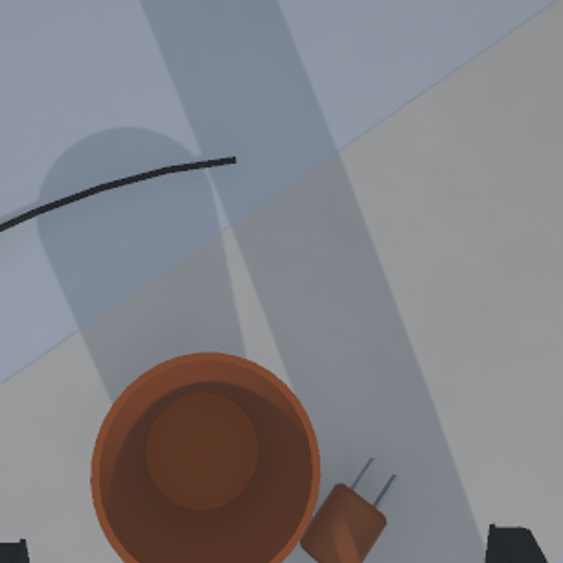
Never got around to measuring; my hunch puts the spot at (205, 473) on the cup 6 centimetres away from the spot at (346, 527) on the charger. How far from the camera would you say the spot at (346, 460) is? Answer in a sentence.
The camera is 36.6 centimetres from the spot at (346, 460).
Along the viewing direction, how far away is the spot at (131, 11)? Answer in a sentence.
The camera is 38.5 centimetres from the spot at (131, 11).
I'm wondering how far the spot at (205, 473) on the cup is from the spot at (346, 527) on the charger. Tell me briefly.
Roughly 6.8 centimetres.
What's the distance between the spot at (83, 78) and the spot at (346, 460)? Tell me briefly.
Somewhere around 23.5 centimetres.
